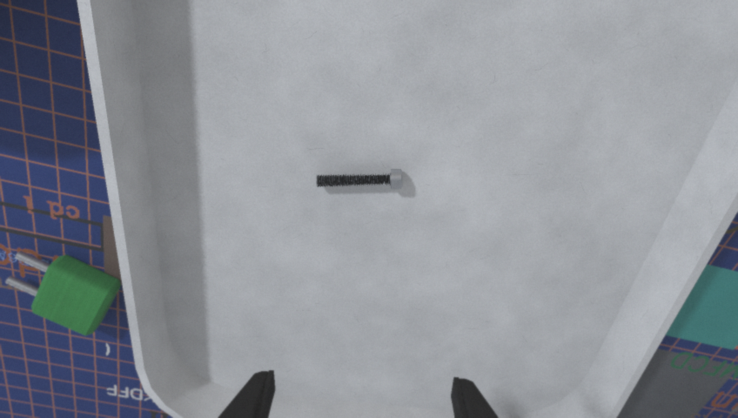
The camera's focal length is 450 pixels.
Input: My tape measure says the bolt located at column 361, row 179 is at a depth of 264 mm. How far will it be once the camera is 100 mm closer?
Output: That comes to 164 mm.
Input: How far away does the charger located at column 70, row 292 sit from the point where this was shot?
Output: That's 298 mm.
